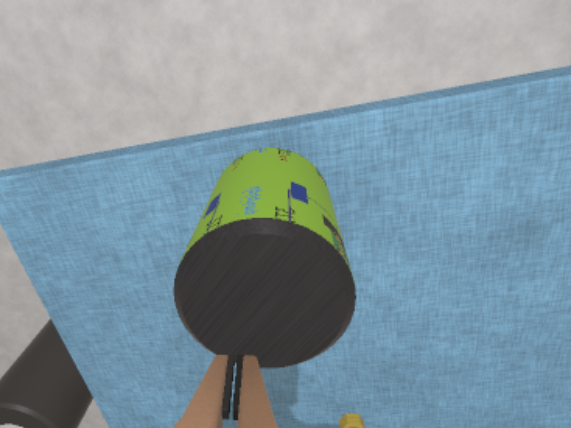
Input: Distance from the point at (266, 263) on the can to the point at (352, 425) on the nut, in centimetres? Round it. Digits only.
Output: 25
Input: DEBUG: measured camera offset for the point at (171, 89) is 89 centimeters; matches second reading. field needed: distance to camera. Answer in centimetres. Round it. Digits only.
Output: 89
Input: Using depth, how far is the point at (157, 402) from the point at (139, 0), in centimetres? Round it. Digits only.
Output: 81
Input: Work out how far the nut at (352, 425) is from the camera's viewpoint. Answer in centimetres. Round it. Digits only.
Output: 32
